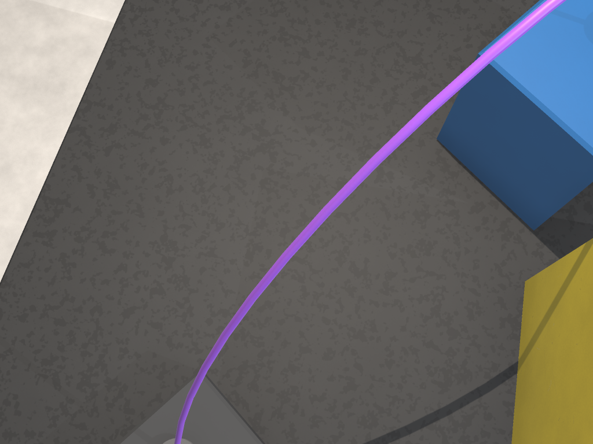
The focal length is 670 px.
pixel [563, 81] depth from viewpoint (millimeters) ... 345
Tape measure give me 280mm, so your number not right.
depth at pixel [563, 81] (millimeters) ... 280
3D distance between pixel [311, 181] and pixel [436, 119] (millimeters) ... 80
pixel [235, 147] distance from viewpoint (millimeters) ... 370
